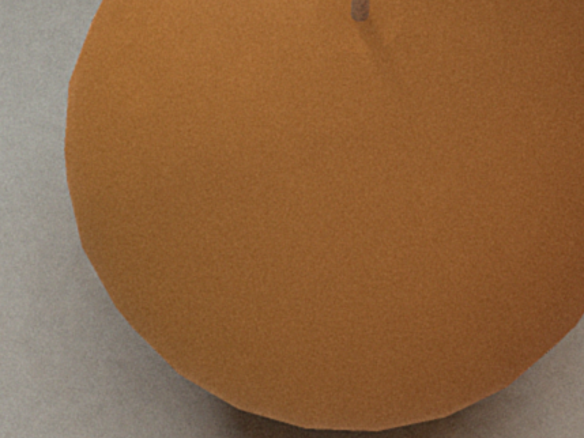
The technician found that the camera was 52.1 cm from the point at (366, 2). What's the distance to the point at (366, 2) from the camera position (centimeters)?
52.1 cm
